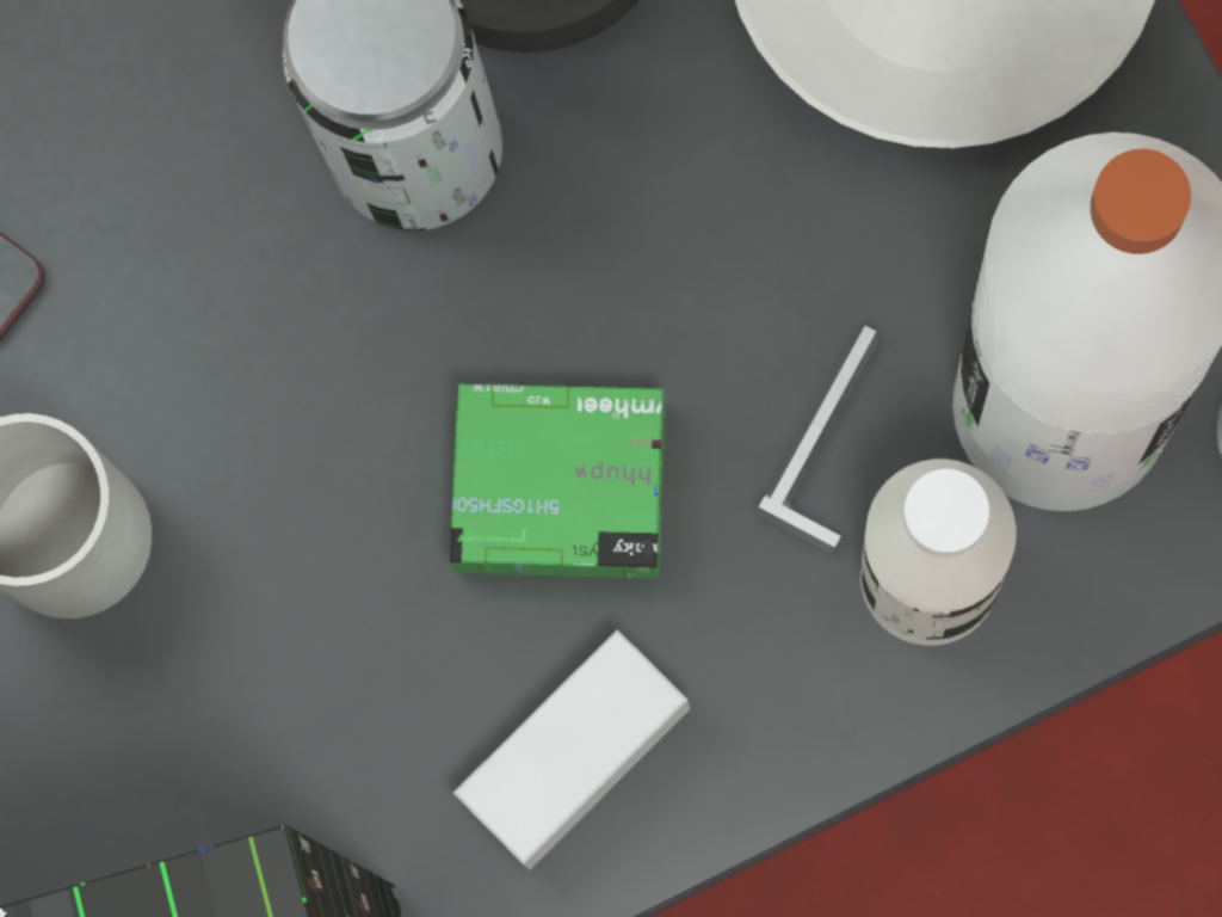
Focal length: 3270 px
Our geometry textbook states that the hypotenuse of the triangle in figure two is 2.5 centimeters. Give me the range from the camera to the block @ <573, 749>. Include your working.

Real span ~ 4.1 cm
Edges: (535, 712), (610, 787)
Apparent span = sqrt((610 - 535)**2 + (787 - 712)**2) = 106 px
Depth = focal length * real span / apparent span = 3270 * 4.1 / 106 = 126.5 cm
